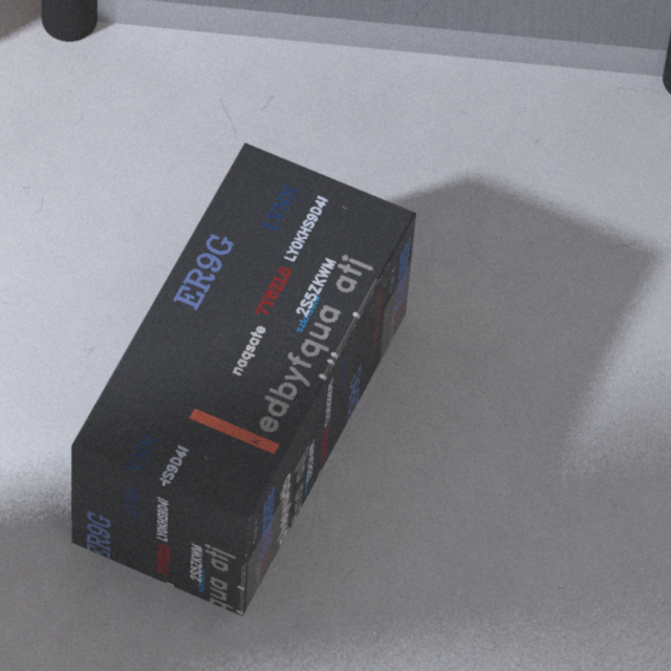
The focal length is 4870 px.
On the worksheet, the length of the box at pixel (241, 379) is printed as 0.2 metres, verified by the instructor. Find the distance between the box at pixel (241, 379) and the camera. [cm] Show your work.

Physical size = 20.0 cm, as given
Edge pixels: (136, 570), (344, 183)
Size in the image = √((344 - 136)² + (570 - 183)²) = 439 px
Depth = focal length · physical size / size in the image = 4870 · 20.0 / 439 = 221.9 cm
